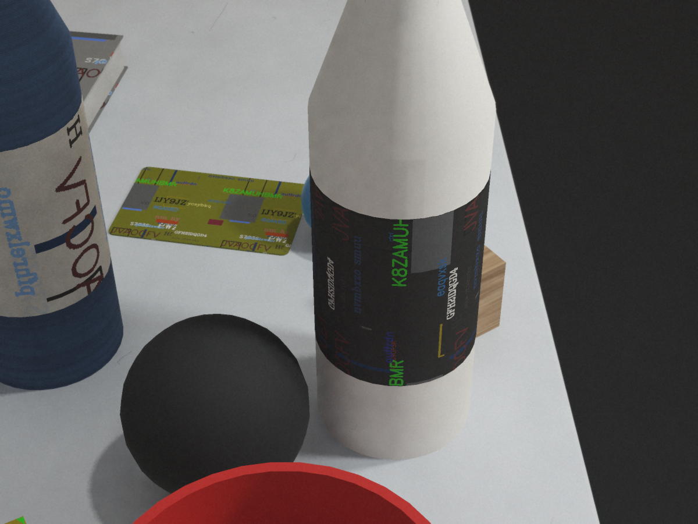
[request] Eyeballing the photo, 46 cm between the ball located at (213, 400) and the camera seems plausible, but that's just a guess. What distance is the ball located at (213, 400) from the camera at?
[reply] ~38.4 cm
